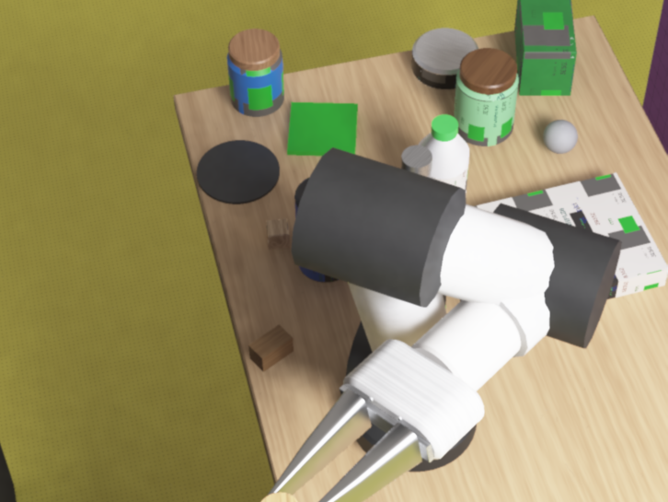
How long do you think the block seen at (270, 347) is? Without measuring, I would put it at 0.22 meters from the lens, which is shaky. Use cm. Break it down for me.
Depth ≈ 175.6 cm
Edge pixels: (252, 360), (289, 335)
Size in the image = √((289 - 252)² + (360 - 335)²) = 45 px
Focal length ≈ 1590 px
Physical size = depth × size in the image / focal length = 175.6 × 45 / 1590 = 5.0 cm
